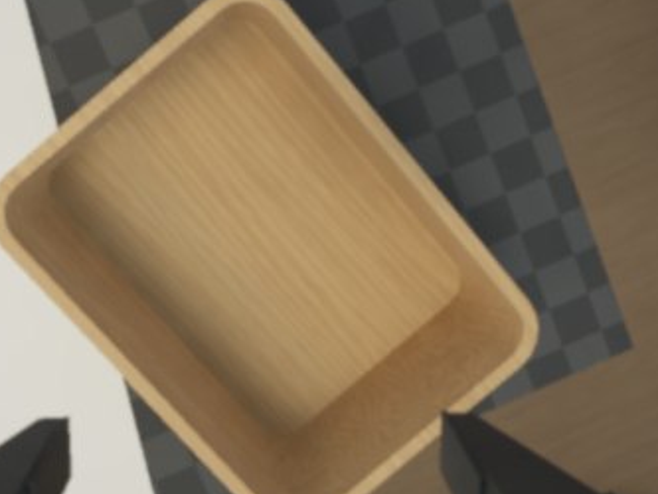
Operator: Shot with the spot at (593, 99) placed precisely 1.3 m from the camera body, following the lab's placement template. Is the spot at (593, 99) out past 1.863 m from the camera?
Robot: No.
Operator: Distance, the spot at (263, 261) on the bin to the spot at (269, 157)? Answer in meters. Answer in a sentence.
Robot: It comes to 0.052 m.
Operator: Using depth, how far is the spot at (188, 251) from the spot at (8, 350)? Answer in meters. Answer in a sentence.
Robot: It comes to 0.101 m.
